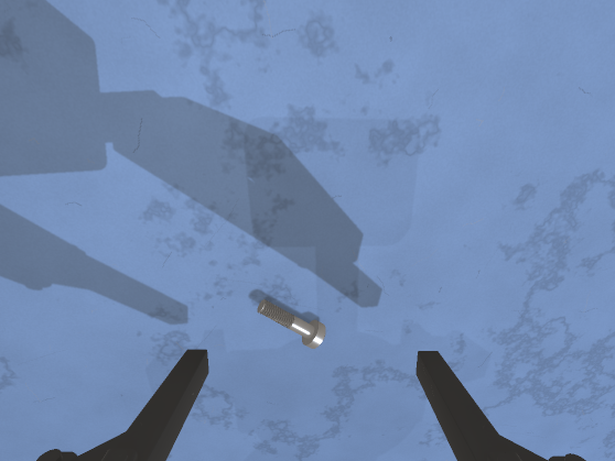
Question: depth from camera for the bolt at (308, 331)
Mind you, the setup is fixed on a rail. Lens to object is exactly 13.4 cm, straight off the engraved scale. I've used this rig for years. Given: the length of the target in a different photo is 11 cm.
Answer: The camera is 13.4 cm from the bolt at (308, 331).

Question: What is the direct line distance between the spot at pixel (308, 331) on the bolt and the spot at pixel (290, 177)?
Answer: I get 6.4 cm.

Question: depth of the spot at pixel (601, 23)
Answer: Depth: 10.1 cm.

